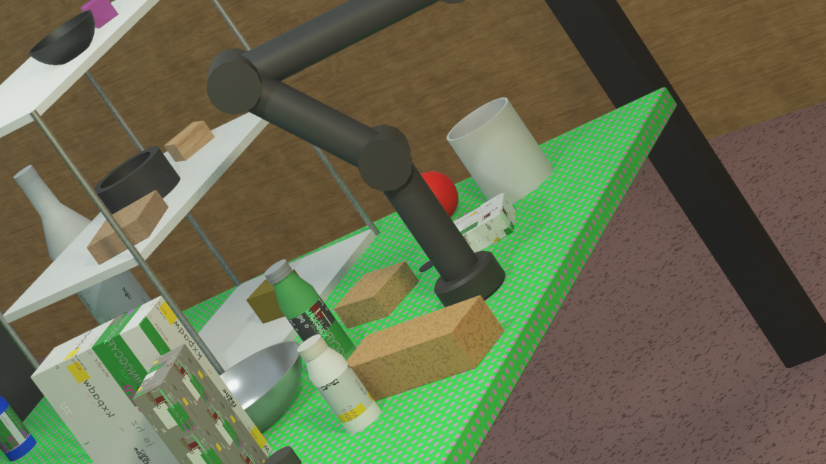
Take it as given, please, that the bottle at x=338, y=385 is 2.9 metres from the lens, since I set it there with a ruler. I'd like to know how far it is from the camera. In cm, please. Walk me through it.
Distance ≈ 290.0 cm (as stated)
There's nothing to calculate: the depth is 290.0 cm.
